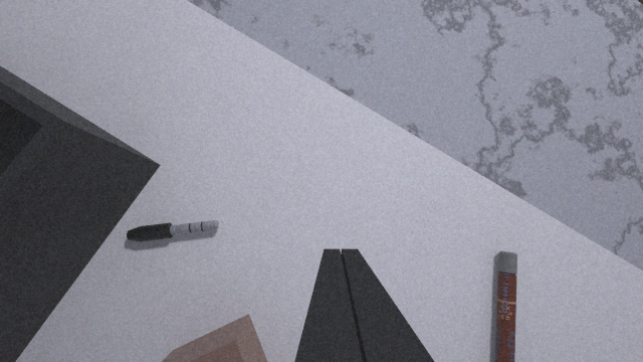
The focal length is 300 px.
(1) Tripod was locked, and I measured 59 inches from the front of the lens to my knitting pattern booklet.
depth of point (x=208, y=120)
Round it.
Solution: ~8 inches
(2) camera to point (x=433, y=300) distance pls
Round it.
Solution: ~8 inches
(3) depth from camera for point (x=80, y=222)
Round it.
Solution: ~6 inches
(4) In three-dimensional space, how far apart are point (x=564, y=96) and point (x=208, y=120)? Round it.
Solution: ~11 inches
